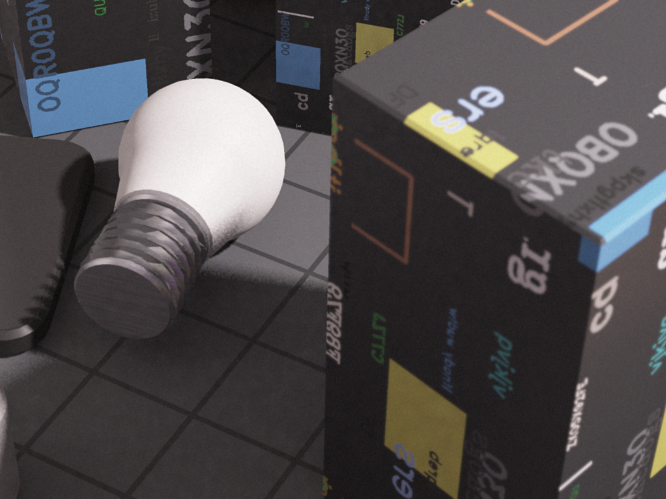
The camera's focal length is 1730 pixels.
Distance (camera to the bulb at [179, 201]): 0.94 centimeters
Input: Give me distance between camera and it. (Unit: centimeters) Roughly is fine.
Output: That 0.94 centimeters doesn't fit this picture. I'd estimate 41 centimeters.
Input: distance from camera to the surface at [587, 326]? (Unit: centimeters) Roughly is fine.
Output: 29 centimeters
